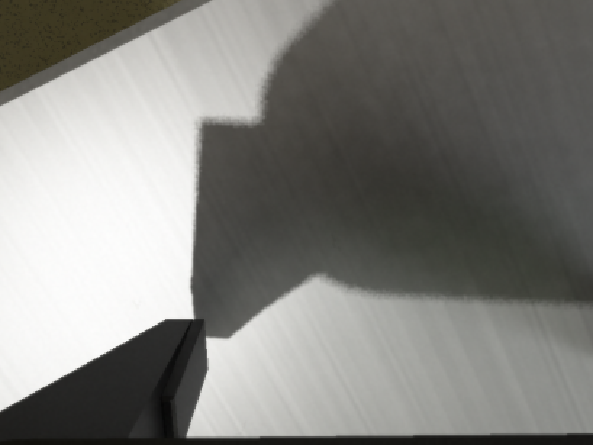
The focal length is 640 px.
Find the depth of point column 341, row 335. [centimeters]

10.9 centimeters

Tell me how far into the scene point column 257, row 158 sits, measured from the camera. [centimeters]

9.9 centimeters

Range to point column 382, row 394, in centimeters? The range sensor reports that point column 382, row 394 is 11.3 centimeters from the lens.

11.3 centimeters

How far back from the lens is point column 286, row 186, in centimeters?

10 centimeters

